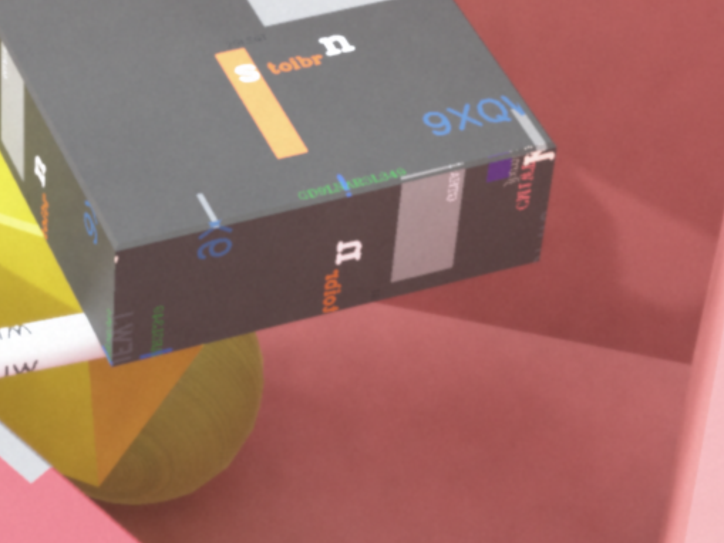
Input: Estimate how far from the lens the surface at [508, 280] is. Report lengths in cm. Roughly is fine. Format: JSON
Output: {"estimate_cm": 79}
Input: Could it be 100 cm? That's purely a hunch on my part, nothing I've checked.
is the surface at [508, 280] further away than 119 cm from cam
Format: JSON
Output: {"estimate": false}
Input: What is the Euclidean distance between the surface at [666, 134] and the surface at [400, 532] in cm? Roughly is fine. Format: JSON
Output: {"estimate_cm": 11}
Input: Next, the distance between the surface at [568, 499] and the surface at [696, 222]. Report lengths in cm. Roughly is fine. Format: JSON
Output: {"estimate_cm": 7}
